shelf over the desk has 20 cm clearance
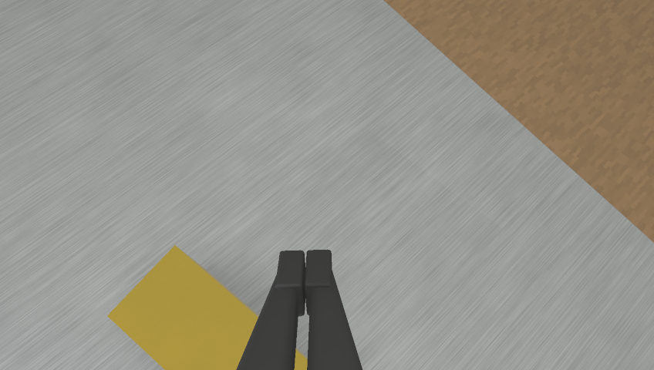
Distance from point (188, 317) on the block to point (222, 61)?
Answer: approx. 21 cm
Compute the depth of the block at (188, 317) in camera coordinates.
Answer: approx. 21 cm
